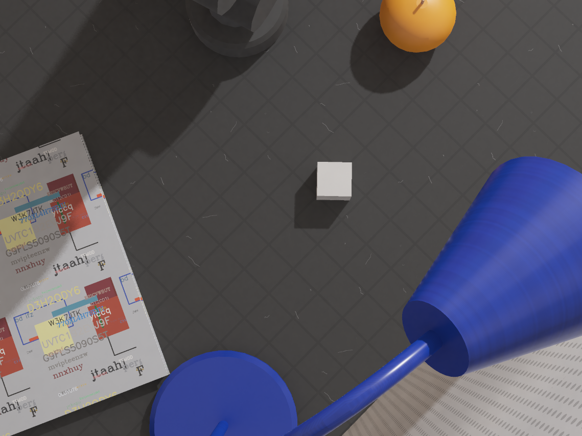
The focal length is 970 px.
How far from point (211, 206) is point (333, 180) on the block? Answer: 116 millimetres
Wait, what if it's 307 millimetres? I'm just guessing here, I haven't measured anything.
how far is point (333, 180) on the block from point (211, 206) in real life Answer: 116 millimetres
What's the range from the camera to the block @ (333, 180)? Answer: 861 millimetres
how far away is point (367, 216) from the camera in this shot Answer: 888 millimetres
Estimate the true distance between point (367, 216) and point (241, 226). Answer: 116 millimetres
